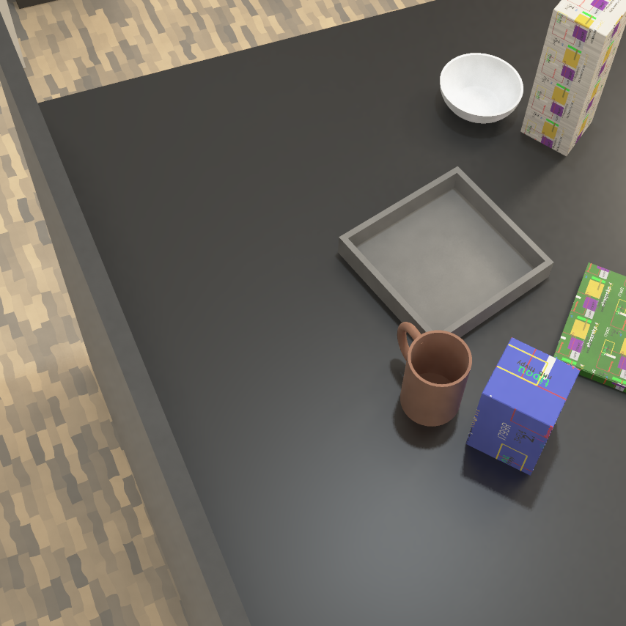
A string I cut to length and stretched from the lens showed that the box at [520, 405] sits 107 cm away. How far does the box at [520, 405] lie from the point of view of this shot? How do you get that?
Depth ≈ 107.0 cm (as stated)
So the depth is 107.0 cm.
